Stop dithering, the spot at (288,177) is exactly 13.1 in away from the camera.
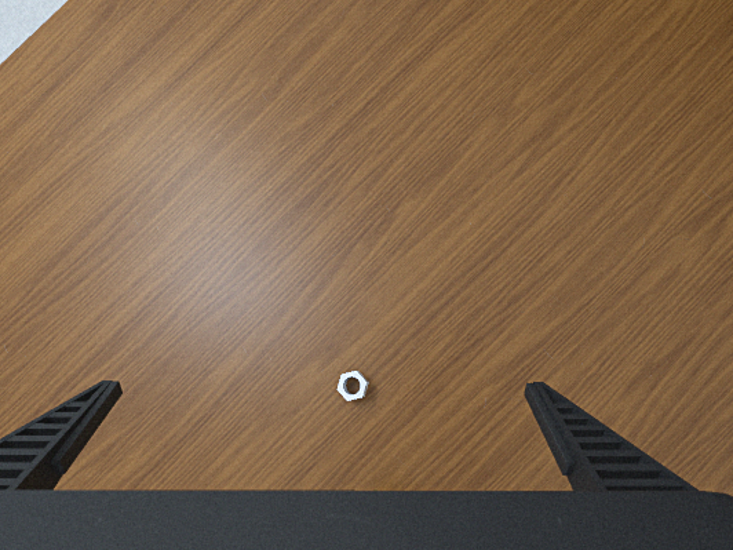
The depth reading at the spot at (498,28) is 13 in.
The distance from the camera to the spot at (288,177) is 13.1 in.
